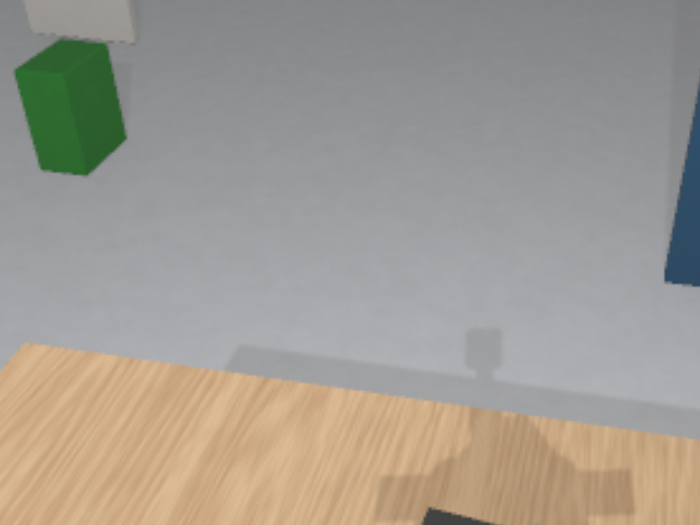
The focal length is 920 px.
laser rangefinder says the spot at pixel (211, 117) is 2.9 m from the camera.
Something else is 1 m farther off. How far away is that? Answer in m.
3.9 m
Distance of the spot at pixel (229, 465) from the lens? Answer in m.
0.55 m
